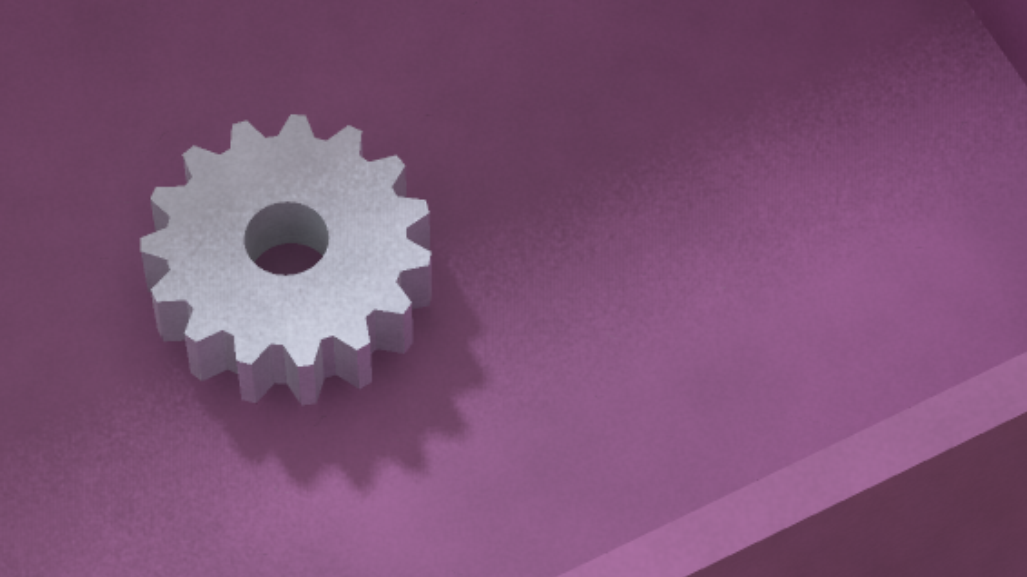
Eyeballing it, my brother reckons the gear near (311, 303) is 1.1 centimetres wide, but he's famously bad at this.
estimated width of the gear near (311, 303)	4.7 centimetres
